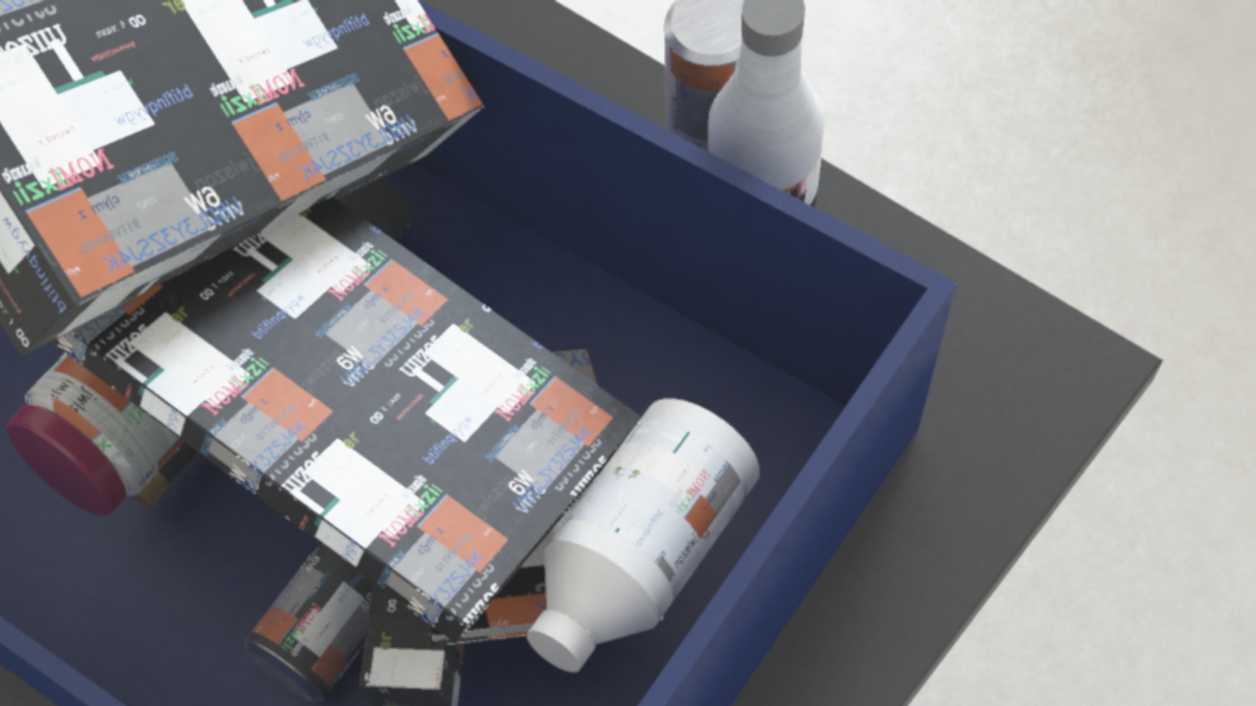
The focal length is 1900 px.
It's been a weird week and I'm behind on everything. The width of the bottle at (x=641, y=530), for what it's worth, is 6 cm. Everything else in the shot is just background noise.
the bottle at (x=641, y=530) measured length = 14 cm
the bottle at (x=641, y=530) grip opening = 6 cm
